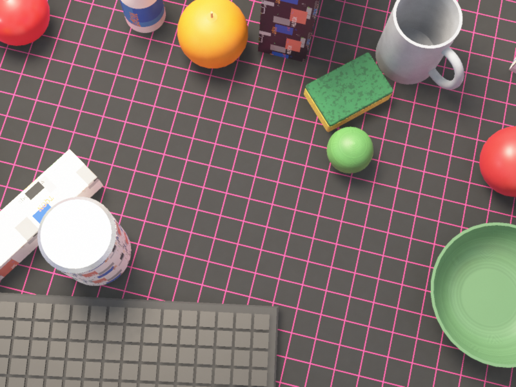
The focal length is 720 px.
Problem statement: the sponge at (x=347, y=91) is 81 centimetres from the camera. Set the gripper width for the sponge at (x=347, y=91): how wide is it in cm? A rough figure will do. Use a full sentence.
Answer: The sponge at (x=347, y=91) measures 6 centimetres across.
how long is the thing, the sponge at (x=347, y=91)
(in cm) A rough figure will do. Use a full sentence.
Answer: The span of the sponge at (x=347, y=91) along its longest direction is 9 centimetres.
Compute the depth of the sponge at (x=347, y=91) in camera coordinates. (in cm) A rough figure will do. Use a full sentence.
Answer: The sponge at (x=347, y=91) has a depth from the camera of 81 centimetres.
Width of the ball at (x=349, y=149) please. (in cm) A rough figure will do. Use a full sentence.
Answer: Measured across, the ball at (x=349, y=149) comes to 5 centimetres.
